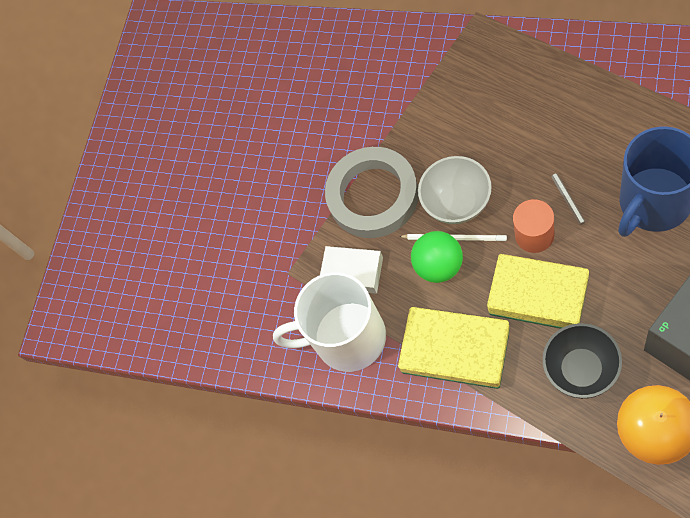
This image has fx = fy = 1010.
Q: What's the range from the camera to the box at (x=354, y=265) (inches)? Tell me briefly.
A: Depth: 47 inches.
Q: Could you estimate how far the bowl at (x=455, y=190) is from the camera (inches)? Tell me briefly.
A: Depth: 48 inches.
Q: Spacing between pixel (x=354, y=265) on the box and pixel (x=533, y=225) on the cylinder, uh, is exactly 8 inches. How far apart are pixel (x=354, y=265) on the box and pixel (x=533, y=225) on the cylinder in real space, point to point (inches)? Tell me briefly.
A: It comes to 8 inches.
